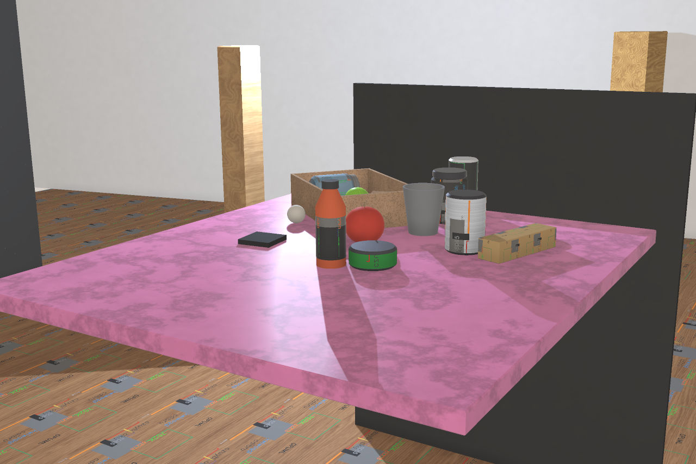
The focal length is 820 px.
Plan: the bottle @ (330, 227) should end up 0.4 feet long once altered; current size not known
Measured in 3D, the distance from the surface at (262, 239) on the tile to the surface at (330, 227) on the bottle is 0.8 feet.
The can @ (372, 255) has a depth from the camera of 4.6 feet.
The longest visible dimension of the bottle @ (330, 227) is 0.5 feet.
